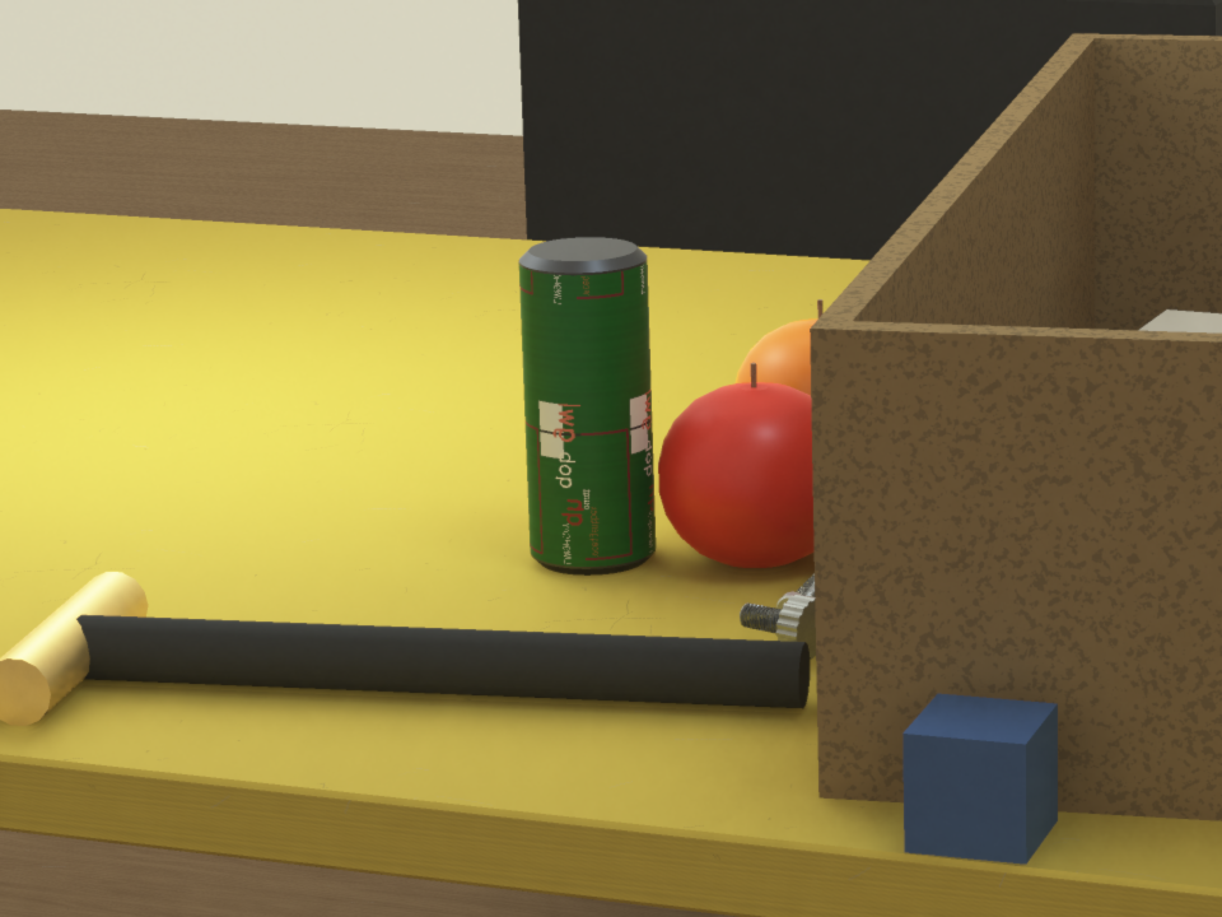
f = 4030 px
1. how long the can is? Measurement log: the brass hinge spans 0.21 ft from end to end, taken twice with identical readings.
0.5 ft
